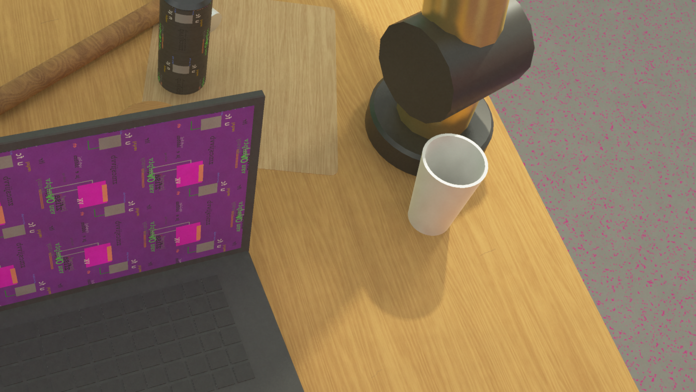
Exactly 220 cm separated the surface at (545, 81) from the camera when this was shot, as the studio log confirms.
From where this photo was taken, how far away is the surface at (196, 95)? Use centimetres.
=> 102.5
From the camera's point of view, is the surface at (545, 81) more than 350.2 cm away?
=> no
